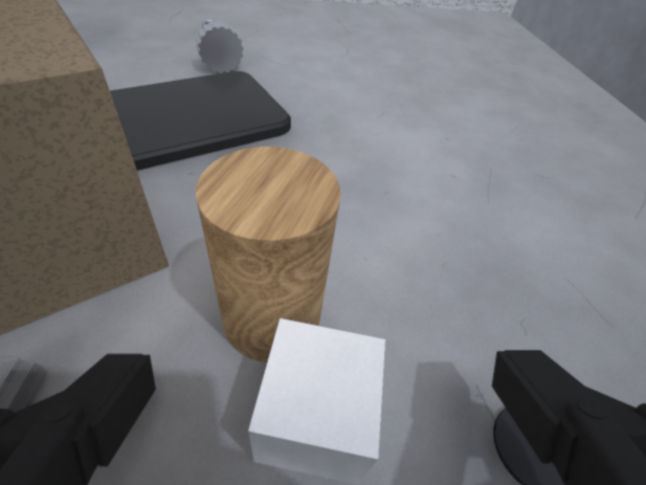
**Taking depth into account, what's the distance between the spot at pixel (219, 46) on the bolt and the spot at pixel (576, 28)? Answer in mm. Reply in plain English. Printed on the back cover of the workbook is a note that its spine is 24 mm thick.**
1441 mm

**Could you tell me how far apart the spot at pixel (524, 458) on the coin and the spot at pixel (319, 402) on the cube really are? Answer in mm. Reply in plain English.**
Roughly 65 mm in a straight line.

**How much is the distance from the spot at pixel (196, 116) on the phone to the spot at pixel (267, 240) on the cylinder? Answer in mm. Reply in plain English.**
About 148 mm.

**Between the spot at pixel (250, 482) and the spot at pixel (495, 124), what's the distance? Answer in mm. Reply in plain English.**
Straight line: 234 mm.

